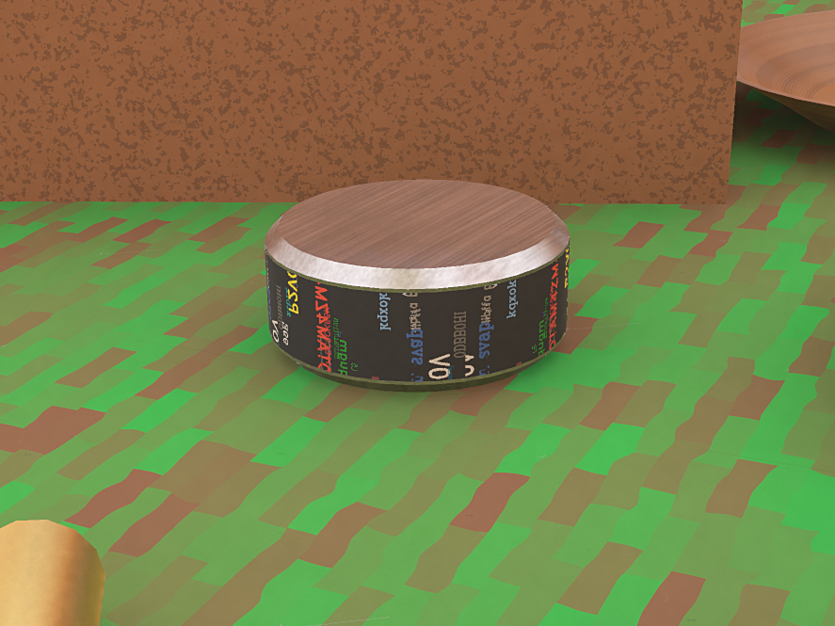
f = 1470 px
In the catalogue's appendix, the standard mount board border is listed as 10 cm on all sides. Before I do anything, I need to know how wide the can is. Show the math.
Depth: about 40.2 cm
Endpoints: (266, 286), (568, 286)
Apparent size = 568 - 266 = 302 px
Real size = depth * apparent size / focal length = 40.2 * 302 / 1470 = 8.3 cm
